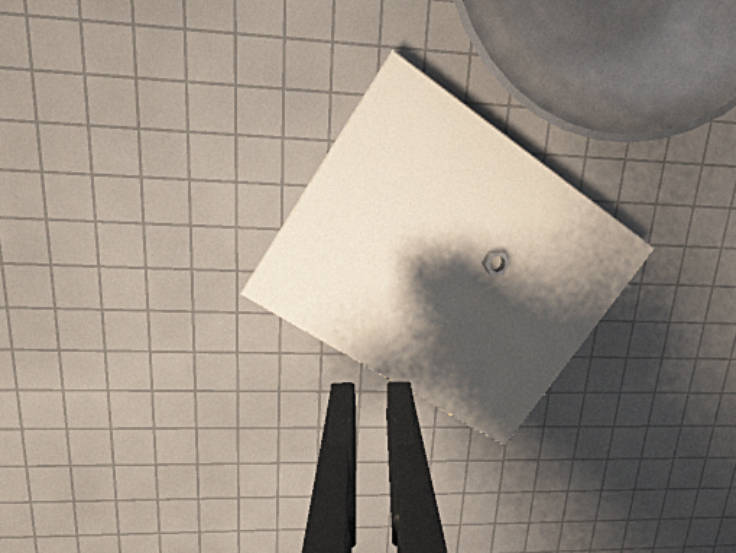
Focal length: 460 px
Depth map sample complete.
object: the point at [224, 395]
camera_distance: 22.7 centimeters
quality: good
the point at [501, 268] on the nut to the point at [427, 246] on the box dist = 3.4 centimeters
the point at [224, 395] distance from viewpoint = 22.7 centimeters
